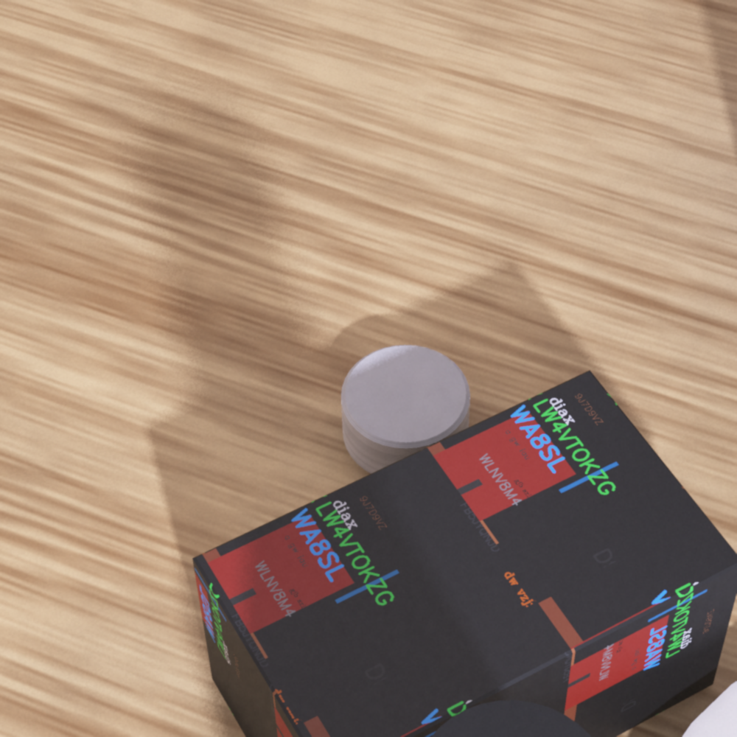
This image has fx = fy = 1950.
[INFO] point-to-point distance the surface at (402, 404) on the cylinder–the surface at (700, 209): 14.3 centimetres.
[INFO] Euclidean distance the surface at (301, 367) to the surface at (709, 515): 13.8 centimetres.
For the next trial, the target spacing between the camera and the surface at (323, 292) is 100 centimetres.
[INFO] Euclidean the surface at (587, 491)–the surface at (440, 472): 4 centimetres.
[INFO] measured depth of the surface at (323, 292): 64.8 centimetres.
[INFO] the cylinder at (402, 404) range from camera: 59.4 centimetres.
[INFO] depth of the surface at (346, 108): 70 centimetres.
